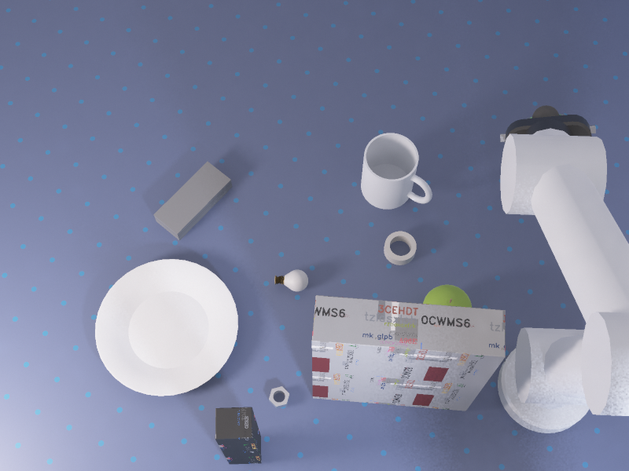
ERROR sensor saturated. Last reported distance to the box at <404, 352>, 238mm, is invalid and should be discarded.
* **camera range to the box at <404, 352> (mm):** 1010
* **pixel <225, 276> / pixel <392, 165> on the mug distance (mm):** 313
